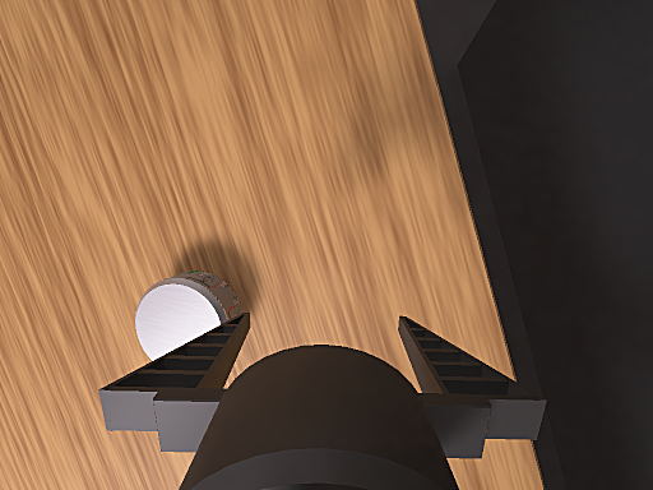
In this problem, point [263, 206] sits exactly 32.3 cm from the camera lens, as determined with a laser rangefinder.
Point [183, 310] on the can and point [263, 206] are 13.9 cm apart.
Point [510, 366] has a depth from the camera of 30.4 cm.
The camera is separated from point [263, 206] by 32.3 cm.
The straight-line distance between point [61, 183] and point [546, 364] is 140.5 cm.
